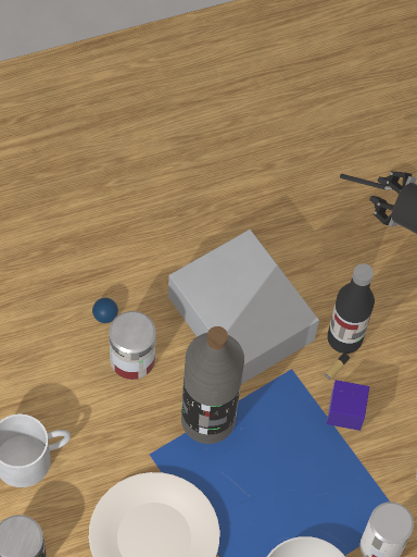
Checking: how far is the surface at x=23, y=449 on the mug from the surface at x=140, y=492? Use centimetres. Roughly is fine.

20 cm

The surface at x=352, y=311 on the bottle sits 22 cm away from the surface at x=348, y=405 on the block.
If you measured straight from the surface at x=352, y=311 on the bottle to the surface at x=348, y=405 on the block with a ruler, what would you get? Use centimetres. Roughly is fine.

22 cm

